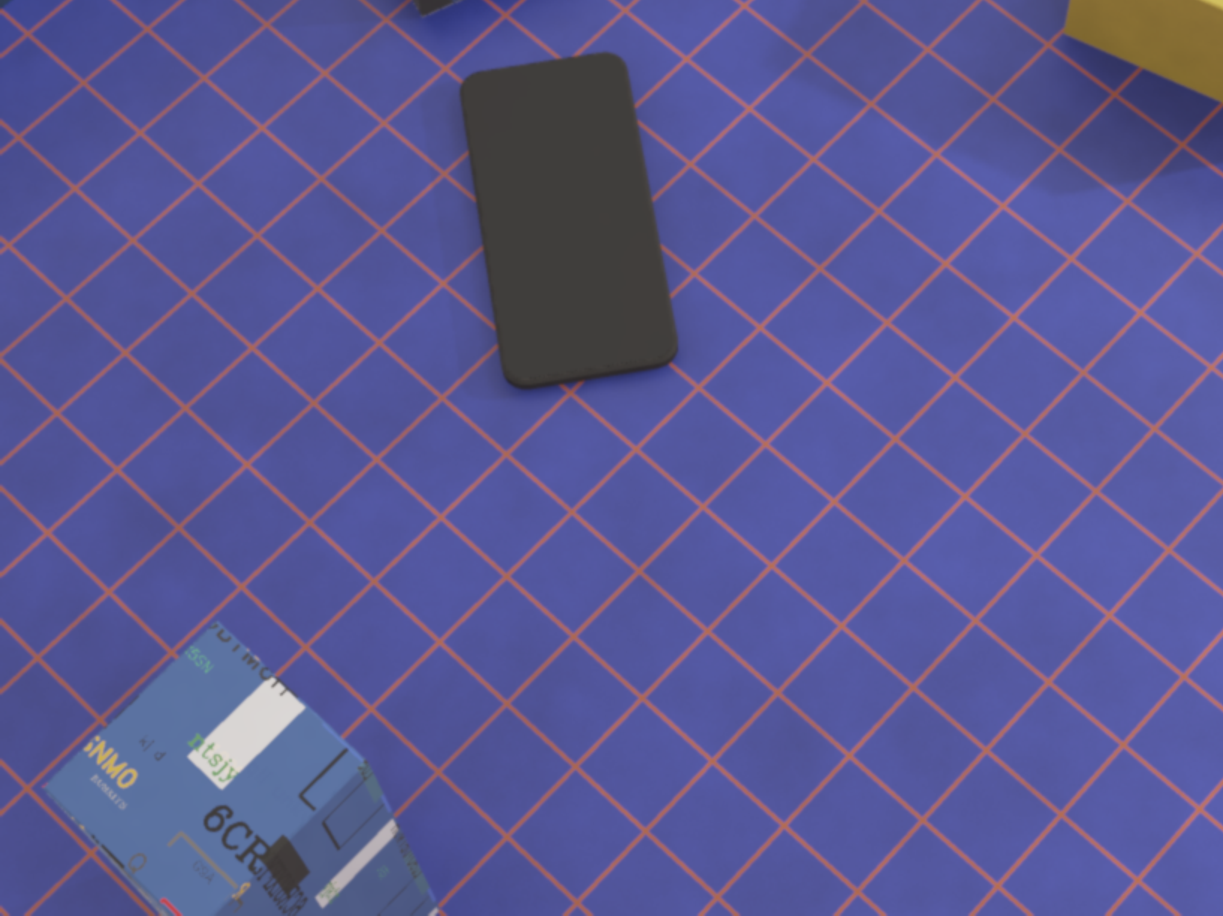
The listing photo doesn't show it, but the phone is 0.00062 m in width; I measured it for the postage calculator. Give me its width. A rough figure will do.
That 0.00062 m doesn't fit this picture. I'd estimate 0.07 m.
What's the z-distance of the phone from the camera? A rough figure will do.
It's about 1.07 m away.
